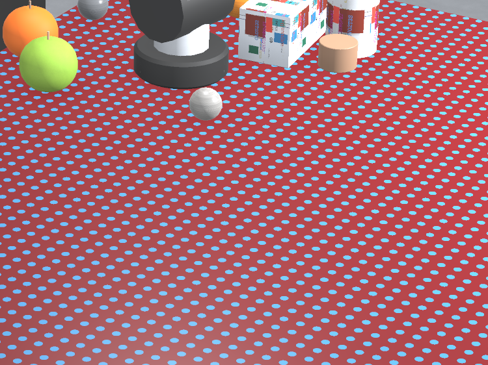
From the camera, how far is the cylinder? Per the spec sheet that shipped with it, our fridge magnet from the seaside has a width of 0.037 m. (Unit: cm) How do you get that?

True span ≈ 4.8 cm
Edges: (318, 53), (357, 53)
Span in pixels = 357 − 318 = 39 px
Focal length ≈ 2120 px
Distance from the camera = focal length × true span ÷ span in pixels = 2120 × 4.8 ÷ 39 = 260.9 cm
